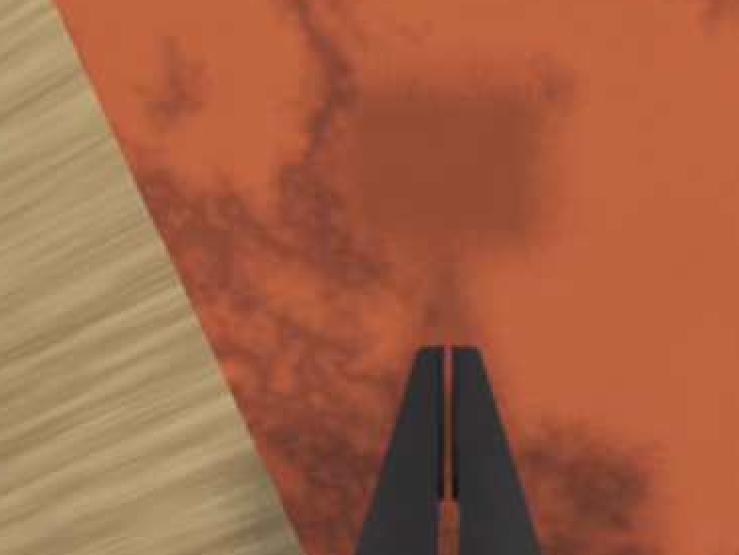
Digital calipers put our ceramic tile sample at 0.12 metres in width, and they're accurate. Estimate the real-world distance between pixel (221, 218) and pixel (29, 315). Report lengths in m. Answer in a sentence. As the crow flies, pixel (221, 218) to pixel (29, 315) is 0.079 metres.
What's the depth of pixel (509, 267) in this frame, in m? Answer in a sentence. The camera sees pixel (509, 267) at a depth of 0.238 metres.
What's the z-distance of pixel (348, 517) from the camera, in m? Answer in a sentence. The camera is separated from pixel (348, 517) by 0.287 metres.
